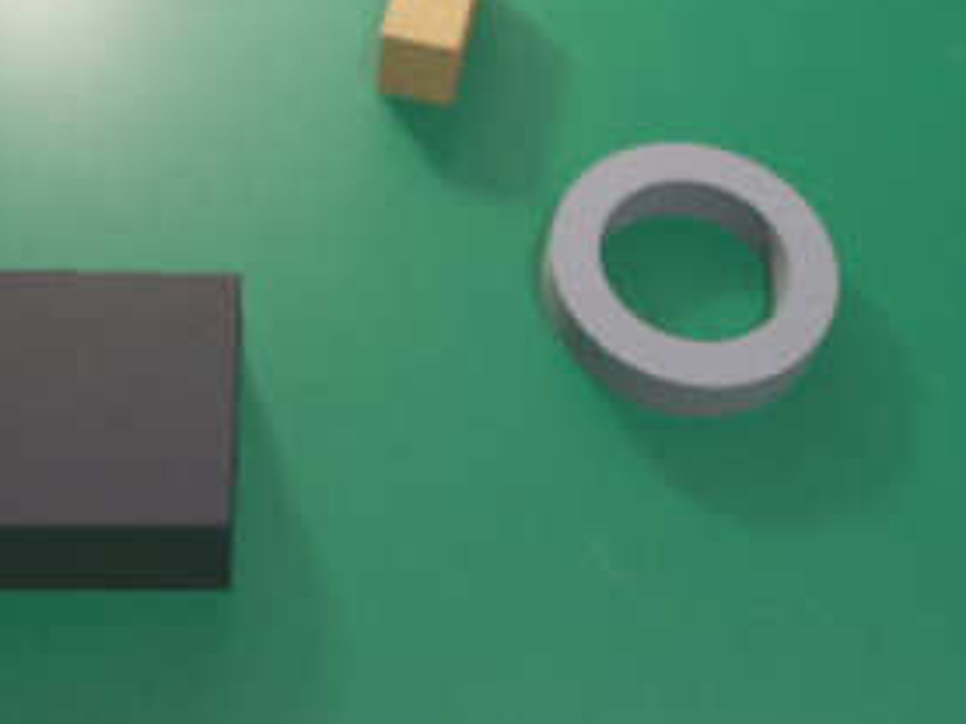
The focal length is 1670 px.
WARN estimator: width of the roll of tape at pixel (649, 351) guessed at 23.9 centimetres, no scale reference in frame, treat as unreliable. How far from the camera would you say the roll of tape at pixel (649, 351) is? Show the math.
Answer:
Actual span ≈ 11.1 cm
Edge pixels: (556, 215), (816, 344)
Apparent span = √((816 − 556)² + (344 − 215)²) = 290 px
Distance from the camera = focal length × actual span ÷ apparent span = 1670 × 11.1 ÷ 290 = 63.9 cm
